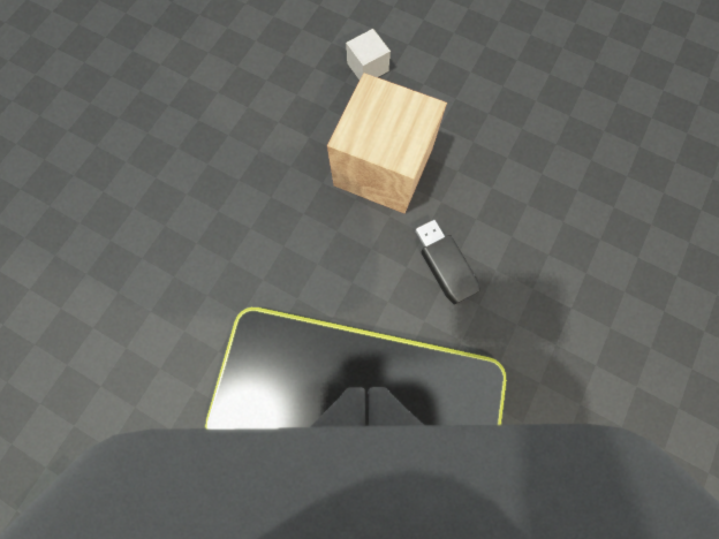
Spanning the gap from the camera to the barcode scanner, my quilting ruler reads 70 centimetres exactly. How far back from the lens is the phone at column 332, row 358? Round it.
~21 centimetres
